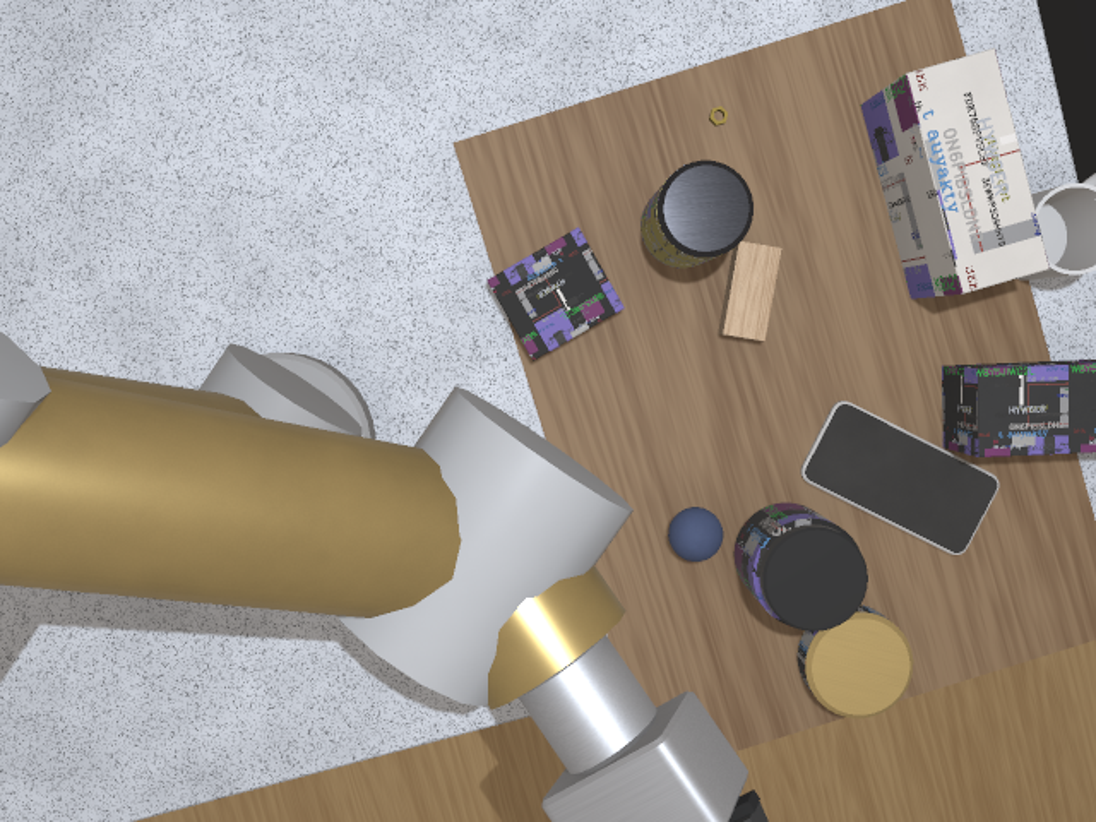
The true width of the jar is 78 millimeters.
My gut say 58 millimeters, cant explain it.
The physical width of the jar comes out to 78 millimeters.
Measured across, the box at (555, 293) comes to 80 millimeters.
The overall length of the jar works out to 111 millimeters.
